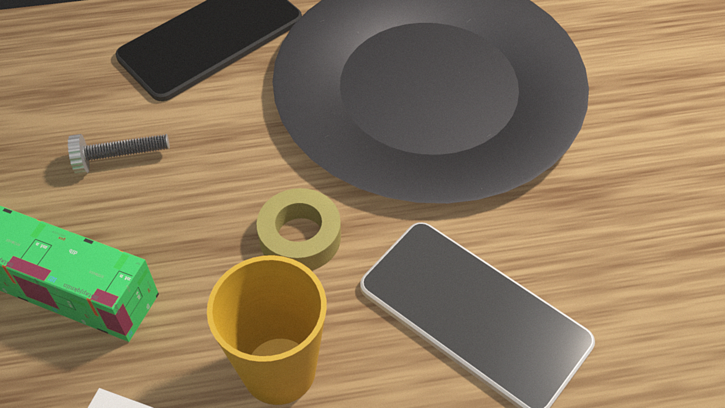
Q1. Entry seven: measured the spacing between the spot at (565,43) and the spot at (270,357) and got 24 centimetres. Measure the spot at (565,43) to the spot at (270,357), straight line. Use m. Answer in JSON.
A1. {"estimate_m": 0.24}

